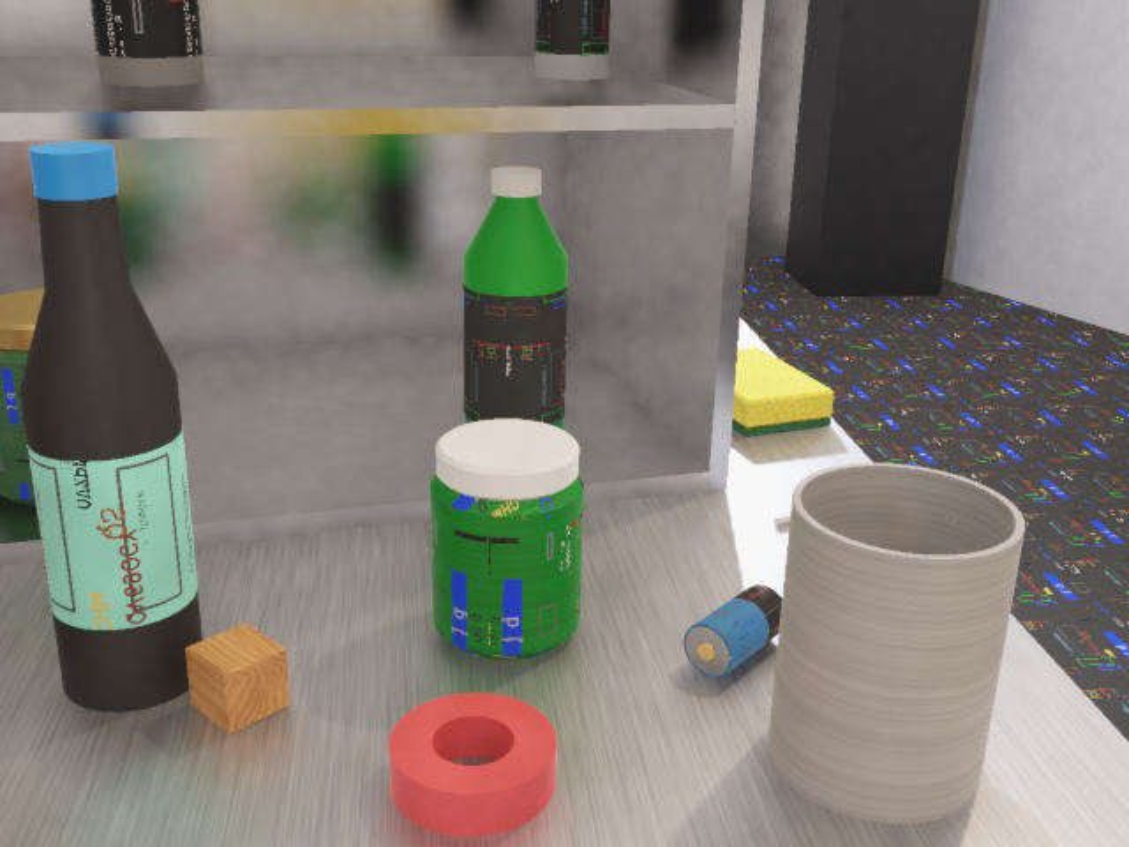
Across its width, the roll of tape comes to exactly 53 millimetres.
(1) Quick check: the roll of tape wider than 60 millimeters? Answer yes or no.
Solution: No
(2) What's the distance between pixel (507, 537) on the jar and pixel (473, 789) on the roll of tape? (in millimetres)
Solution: 105
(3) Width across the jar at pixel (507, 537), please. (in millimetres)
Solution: 58
